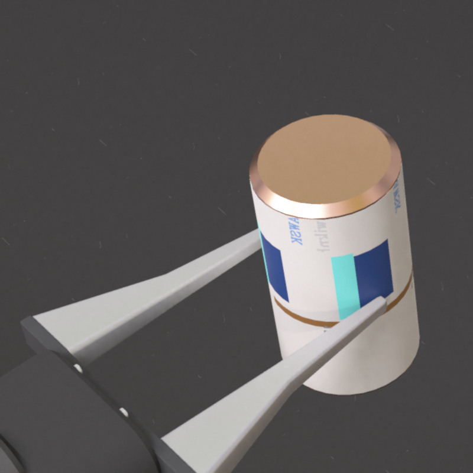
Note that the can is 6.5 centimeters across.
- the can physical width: 6.5 centimeters
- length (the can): 13.3 centimeters
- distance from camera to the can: 78.1 centimeters
